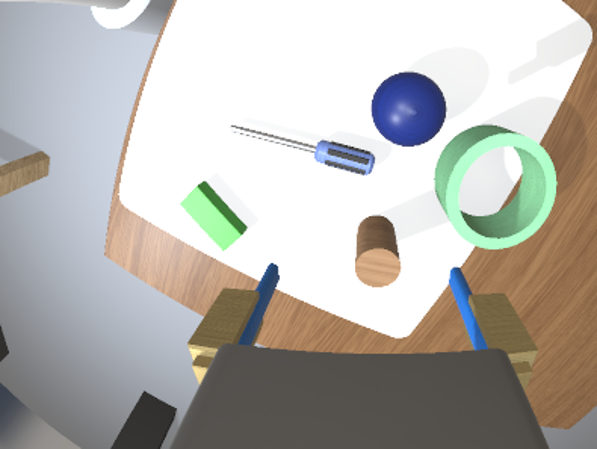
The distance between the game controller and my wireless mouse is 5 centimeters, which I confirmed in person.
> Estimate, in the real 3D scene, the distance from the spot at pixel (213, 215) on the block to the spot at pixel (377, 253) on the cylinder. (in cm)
It's about 15.4 cm.
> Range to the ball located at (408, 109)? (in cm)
Roughly 20.5 cm from the viewpoint.
